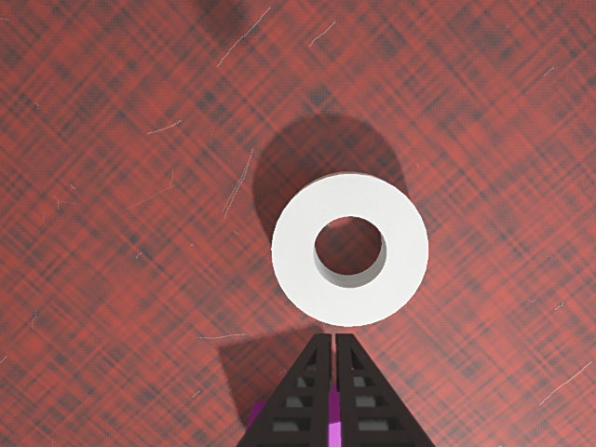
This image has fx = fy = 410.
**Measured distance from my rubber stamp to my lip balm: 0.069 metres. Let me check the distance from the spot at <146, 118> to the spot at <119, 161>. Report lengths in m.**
About 0.024 metres.

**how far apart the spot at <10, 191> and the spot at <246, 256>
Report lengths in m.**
Looks like 0.114 metres.

